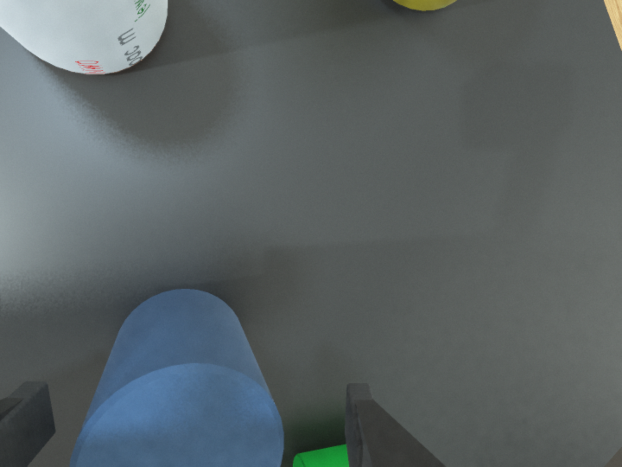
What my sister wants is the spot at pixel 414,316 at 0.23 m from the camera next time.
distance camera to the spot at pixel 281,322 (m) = 0.173
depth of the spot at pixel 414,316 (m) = 0.195
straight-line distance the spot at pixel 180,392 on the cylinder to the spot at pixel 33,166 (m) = 0.1
